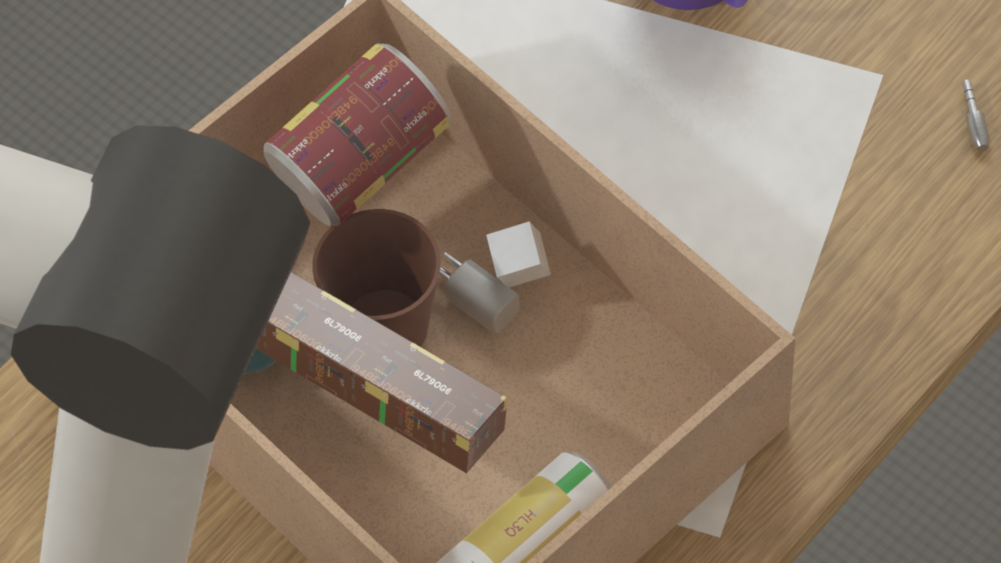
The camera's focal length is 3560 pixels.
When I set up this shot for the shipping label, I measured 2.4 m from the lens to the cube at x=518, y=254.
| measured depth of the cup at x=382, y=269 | 2.4 m |
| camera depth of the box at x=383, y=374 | 2.3 m |
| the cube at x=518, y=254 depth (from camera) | 2.4 m |
